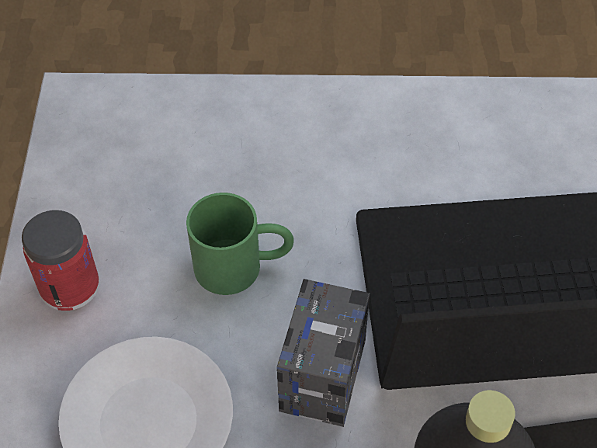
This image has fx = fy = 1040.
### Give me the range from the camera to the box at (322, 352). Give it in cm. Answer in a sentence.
The depth is 95cm.

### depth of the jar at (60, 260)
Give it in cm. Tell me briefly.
101cm from the camera.

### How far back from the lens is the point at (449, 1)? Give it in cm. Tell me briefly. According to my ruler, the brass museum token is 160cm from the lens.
Looks like 272cm.

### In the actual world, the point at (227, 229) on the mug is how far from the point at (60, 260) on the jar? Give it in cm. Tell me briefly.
Looks like 19cm.

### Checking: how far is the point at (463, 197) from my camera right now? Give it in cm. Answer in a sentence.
I'd estimate 117cm.

